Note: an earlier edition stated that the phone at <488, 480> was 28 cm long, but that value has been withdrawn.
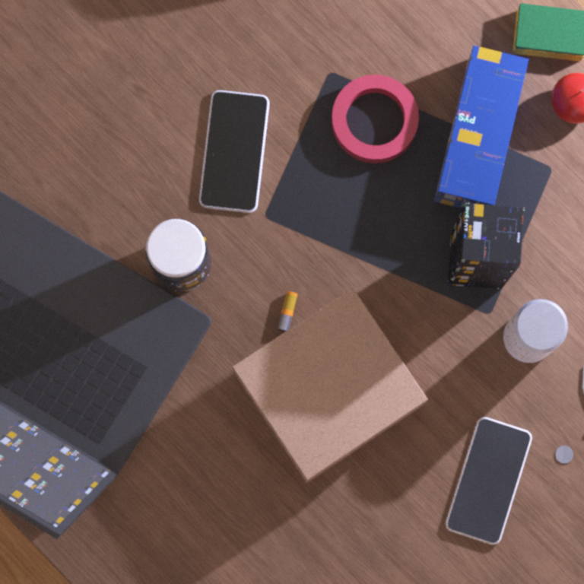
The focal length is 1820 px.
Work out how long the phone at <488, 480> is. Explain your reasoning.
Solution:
Distance ≈ 229.1 cm
Endpoints: (471, 537), (506, 424)
Size in the image = √((506 − 471)² + (537 − 424)²) = 118 px
Physical size = distance × size in the image / focal length = 229.1 × 118 / 1820 = 14.9 cm
